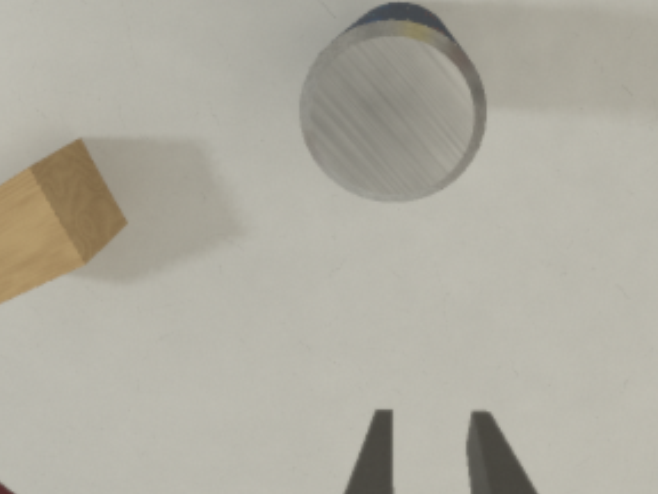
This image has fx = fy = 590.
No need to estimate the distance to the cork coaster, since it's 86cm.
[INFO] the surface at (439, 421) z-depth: 37.4cm
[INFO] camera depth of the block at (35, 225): 28.5cm
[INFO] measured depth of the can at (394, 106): 15.6cm
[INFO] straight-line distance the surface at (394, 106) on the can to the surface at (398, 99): 0.2cm
